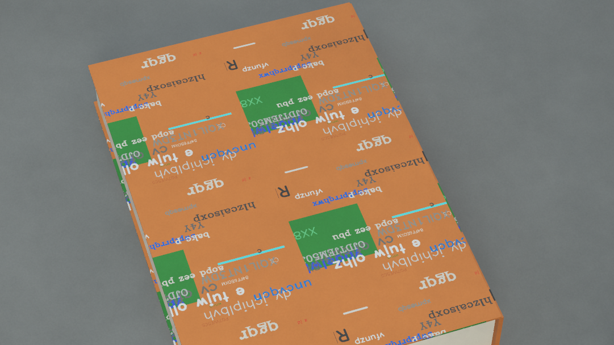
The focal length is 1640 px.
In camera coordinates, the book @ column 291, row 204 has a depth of 694 mm.
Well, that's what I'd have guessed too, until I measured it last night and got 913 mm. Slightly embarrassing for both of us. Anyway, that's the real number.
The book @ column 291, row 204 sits 913 mm from the camera.
